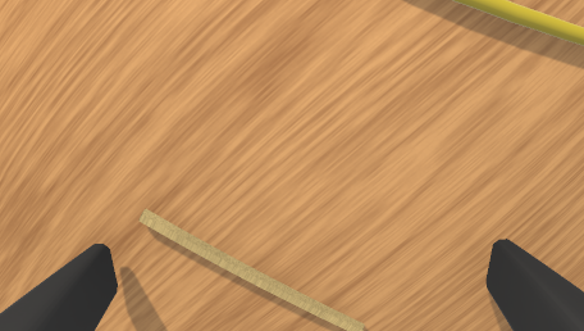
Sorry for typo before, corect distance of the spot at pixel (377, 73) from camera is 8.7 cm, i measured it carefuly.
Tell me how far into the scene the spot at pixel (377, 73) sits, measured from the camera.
8.7 cm

